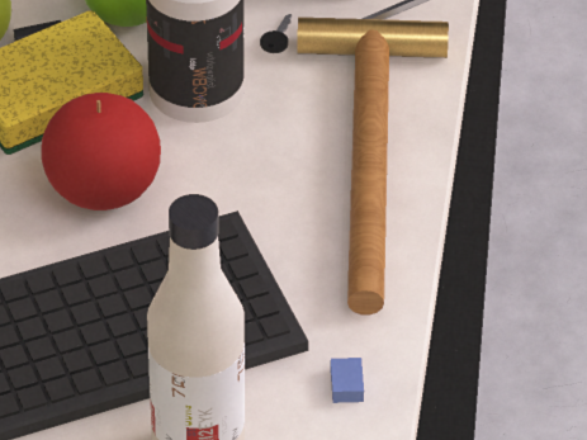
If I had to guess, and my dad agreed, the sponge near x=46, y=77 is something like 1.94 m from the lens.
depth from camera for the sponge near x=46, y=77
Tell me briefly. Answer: Estimated at 2.27 m.
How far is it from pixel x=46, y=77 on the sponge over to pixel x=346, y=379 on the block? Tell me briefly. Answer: Roughly 0.34 m.
